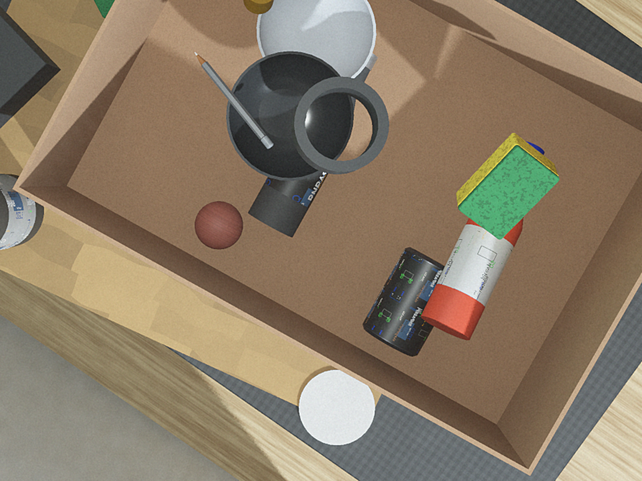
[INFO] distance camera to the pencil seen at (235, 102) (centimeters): 121.8
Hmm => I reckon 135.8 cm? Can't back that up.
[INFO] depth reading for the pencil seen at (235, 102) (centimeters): 121.8
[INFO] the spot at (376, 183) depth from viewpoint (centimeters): 138.2
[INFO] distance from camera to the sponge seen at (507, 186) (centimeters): 121.3
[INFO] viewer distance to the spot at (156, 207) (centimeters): 138.4
